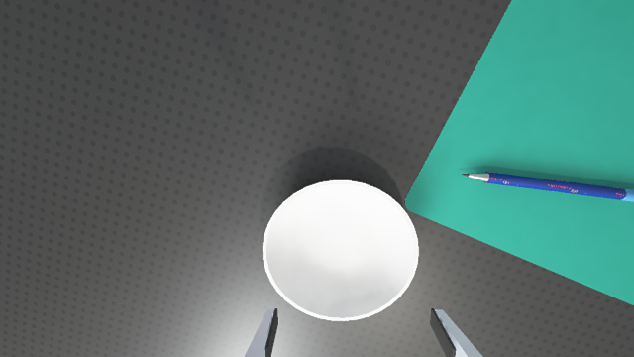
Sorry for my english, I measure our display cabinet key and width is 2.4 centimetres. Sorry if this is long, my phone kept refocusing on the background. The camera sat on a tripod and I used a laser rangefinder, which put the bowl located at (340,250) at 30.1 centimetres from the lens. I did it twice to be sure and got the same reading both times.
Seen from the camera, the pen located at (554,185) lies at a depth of 26.6 centimetres.
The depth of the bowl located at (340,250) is 30.1 centimetres.
